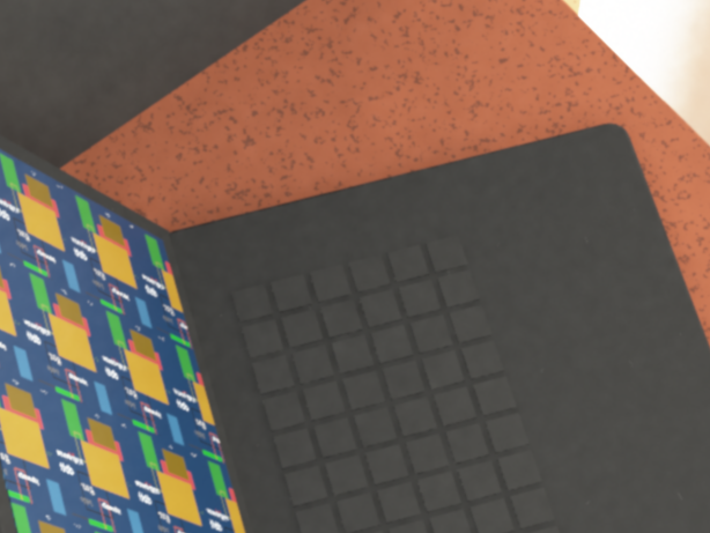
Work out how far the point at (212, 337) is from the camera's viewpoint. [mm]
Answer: 1131
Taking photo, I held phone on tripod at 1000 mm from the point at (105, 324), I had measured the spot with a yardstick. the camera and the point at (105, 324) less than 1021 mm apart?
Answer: yes
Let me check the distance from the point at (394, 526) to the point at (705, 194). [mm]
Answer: 222
